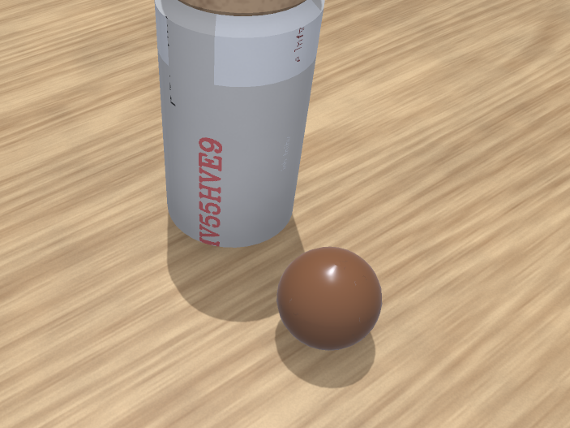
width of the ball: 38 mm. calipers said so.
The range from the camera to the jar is 205 mm.
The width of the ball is 38 mm.
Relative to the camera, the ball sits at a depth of 208 mm.
